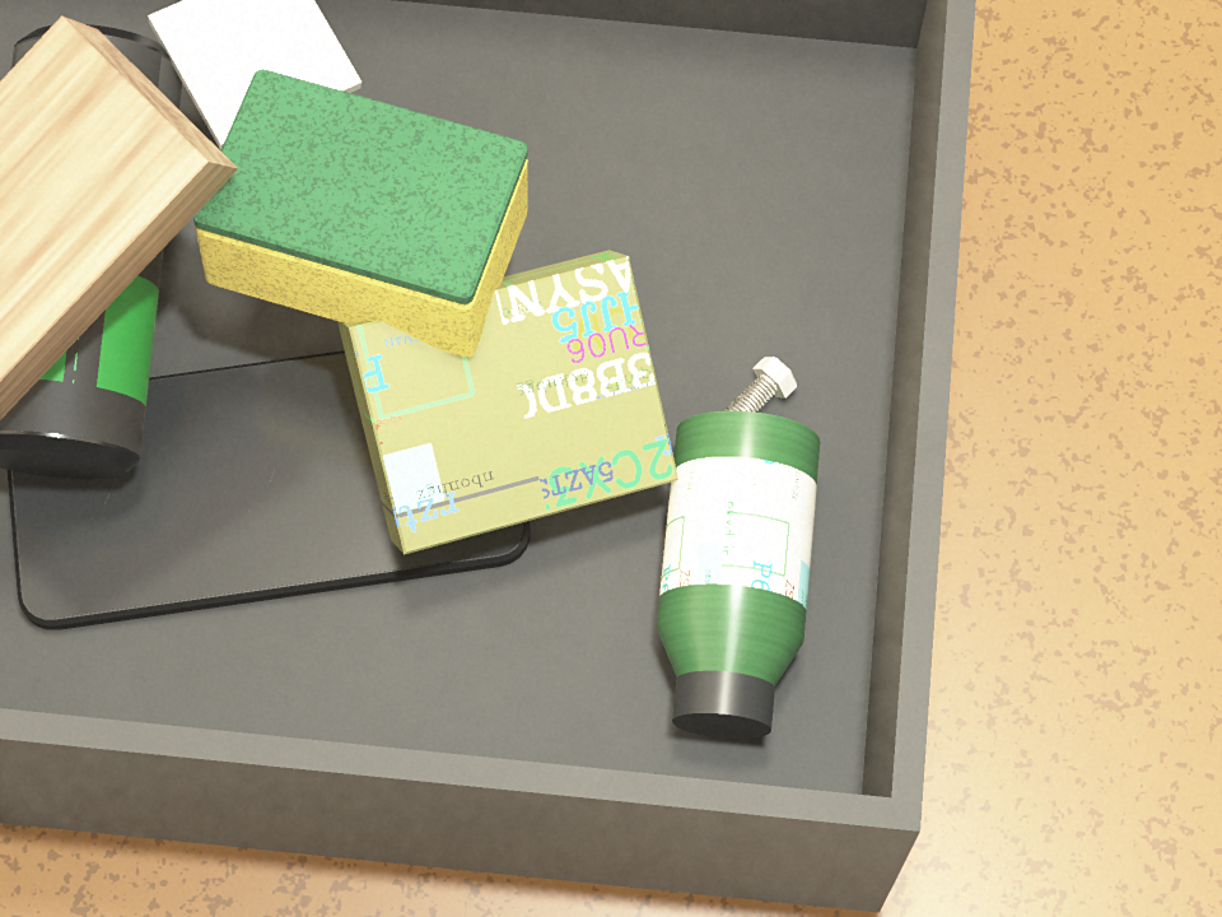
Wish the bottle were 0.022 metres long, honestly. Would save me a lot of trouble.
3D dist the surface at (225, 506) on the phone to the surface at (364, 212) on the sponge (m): 0.122
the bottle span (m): 0.099
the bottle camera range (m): 0.841
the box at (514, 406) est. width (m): 0.089
